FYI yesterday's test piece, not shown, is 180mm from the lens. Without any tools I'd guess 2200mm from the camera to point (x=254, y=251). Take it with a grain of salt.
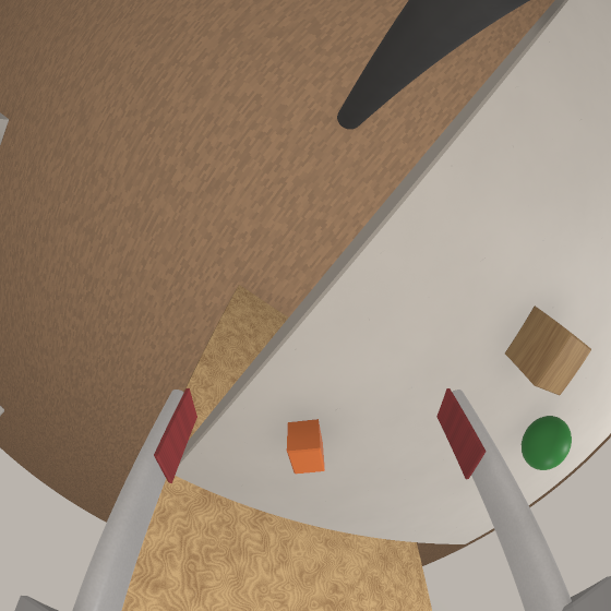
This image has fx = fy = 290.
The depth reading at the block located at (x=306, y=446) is 211mm.
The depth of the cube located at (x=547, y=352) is 169mm.
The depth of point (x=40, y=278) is 1113mm.
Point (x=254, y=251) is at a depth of 1102mm.
